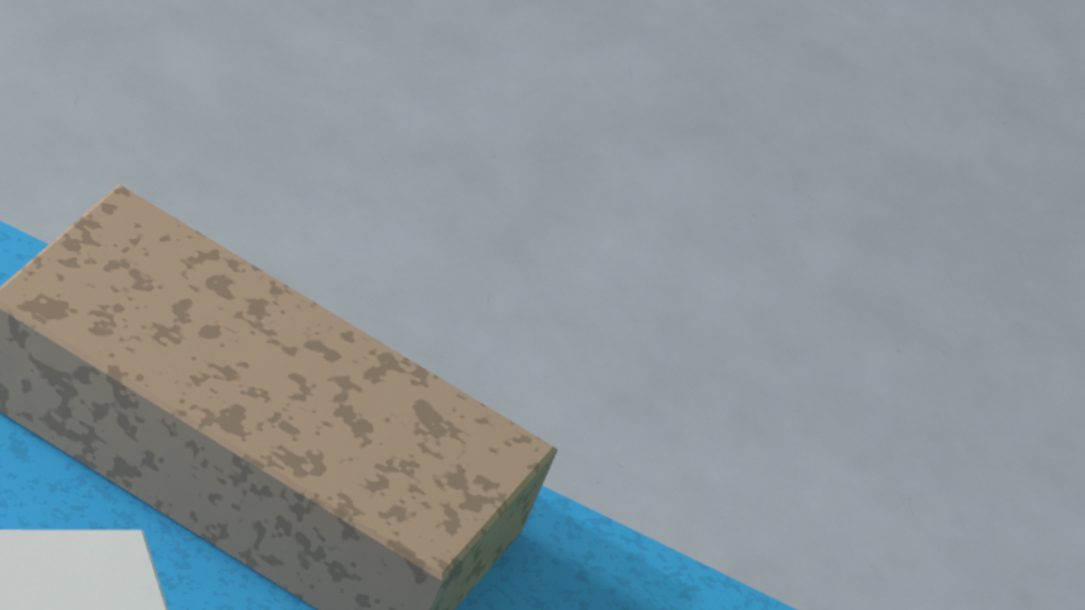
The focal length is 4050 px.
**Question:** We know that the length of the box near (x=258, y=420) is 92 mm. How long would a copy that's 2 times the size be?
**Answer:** It works out to 184 mm.

